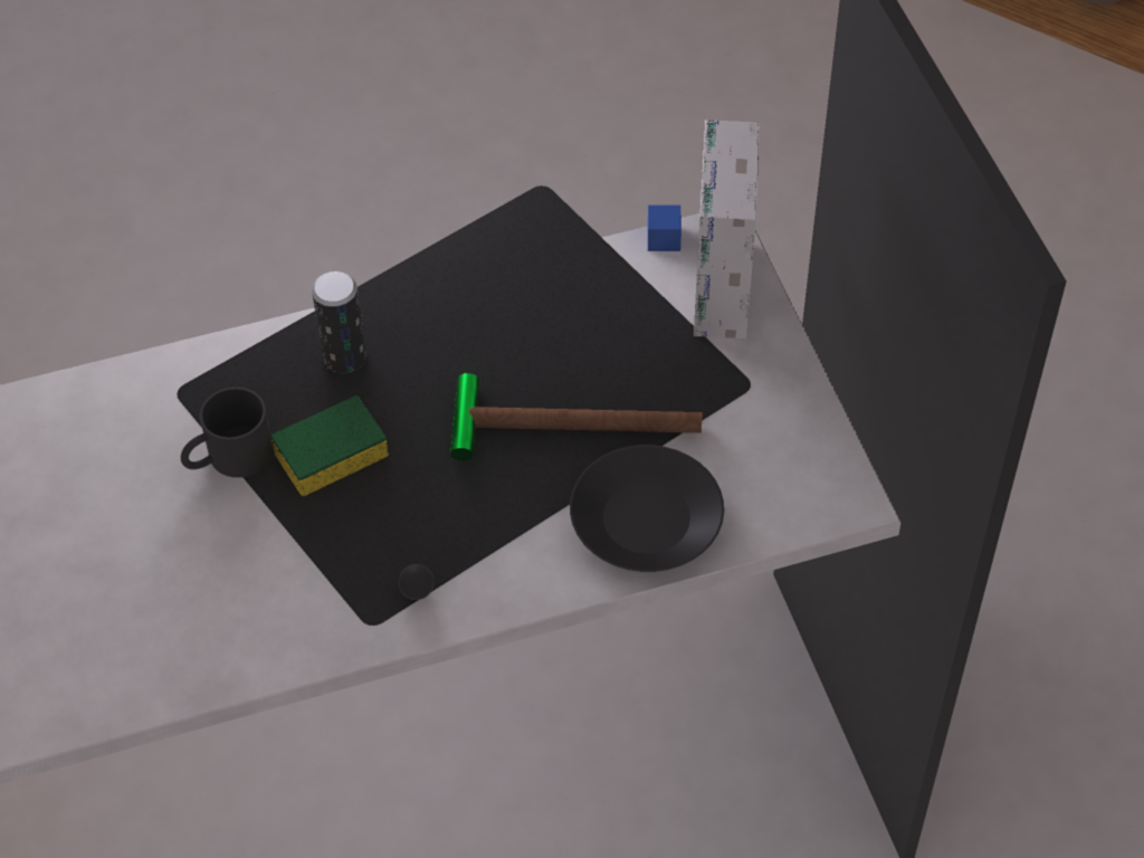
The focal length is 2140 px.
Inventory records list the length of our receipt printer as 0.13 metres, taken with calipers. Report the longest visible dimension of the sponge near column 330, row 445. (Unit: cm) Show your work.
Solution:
Depth ≈ 248.0 cm
Opposite edges: (284, 466), (376, 423)
Span in pixels = sqrt((376 - 284)^2 + (466 - 423)^2) = 102 px
Actual span = depth * span in pixels / focal length = 248.0 * 102 / 2140 = 11.8 cm
